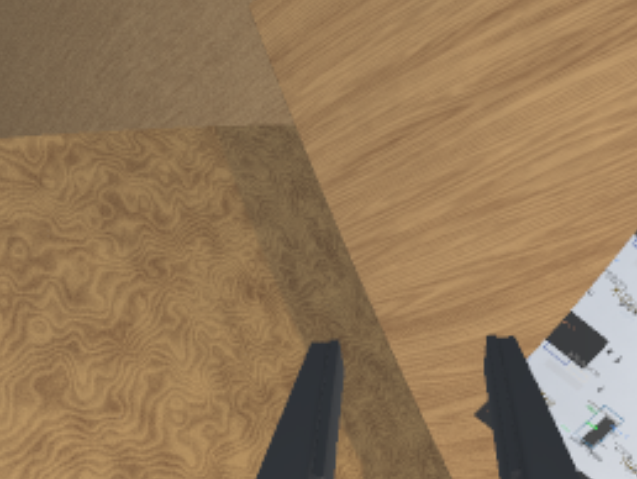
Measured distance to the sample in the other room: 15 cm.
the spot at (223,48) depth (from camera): 167 cm
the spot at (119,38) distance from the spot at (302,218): 161 cm
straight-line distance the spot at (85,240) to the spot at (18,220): 8 cm
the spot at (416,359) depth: 42 cm
